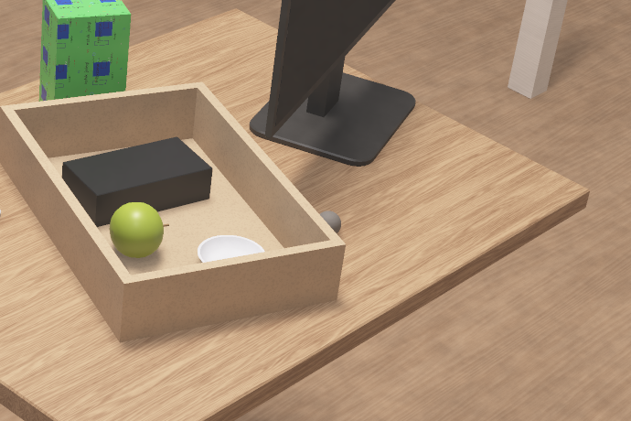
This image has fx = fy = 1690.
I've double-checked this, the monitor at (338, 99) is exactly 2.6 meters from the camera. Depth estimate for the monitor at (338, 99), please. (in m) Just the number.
2.6
